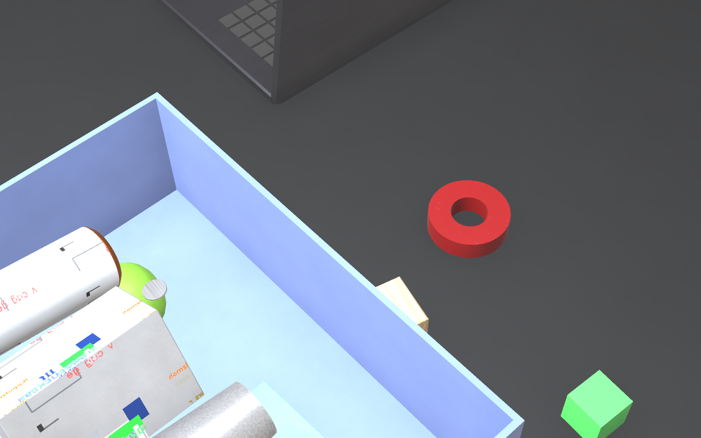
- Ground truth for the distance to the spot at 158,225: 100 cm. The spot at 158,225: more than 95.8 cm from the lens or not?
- Yes
